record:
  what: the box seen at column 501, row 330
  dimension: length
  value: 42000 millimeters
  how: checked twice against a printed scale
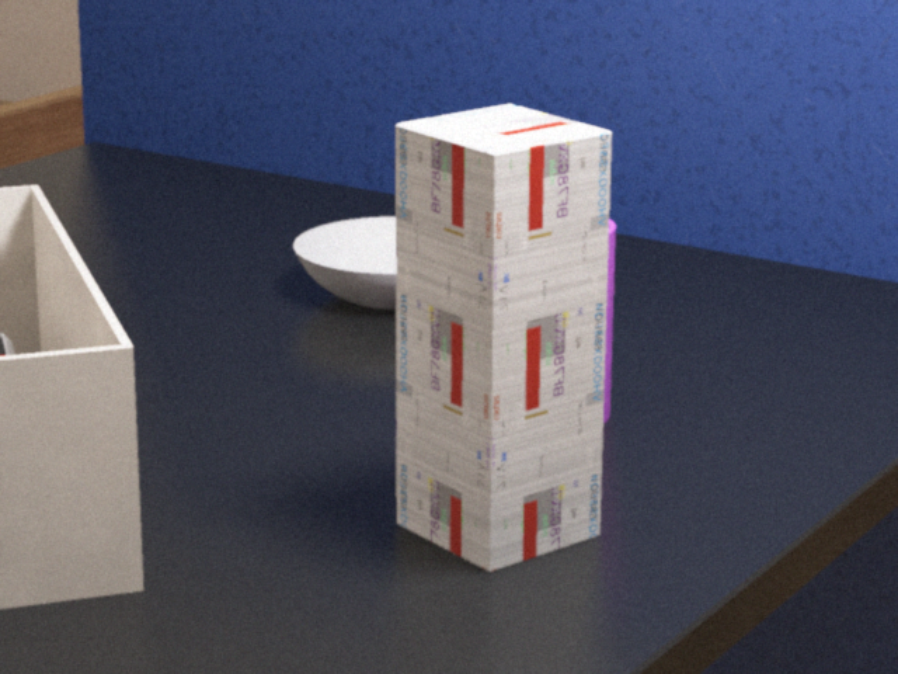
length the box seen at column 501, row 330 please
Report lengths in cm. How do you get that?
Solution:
42000 millimeters can't be right, so I'll go by the picture.
Distance from the camera ~ 105.4 cm
Opposite edges: (503, 106), (503, 567)
Size in pixels = 567 - 106 = 461 px
Focal length ~ 2200 px
Real size = distance from the camera * size in pixels / focal length = 105.4 * 461 / 2200 = 22.1 cm
